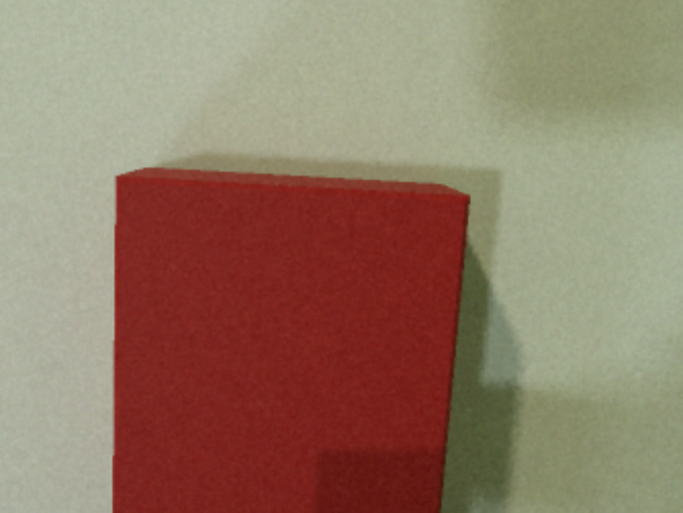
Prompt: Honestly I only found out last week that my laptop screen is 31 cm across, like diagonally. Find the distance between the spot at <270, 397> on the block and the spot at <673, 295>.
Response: 7.5 cm

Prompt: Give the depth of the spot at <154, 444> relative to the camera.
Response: 11.9 cm

